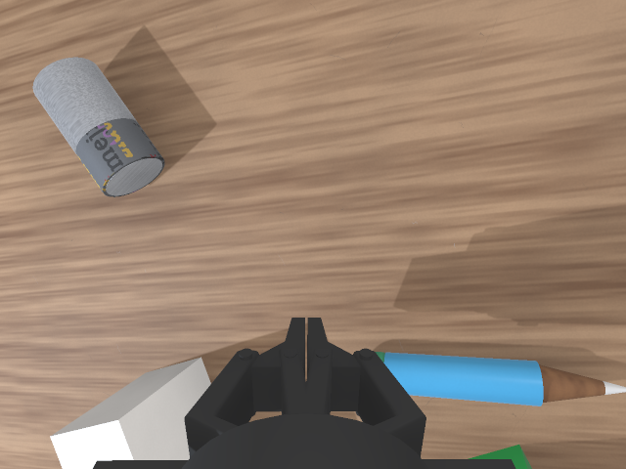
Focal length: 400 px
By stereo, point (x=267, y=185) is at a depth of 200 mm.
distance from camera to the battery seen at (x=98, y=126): 187 mm
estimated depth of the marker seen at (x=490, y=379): 165 mm
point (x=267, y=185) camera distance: 200 mm
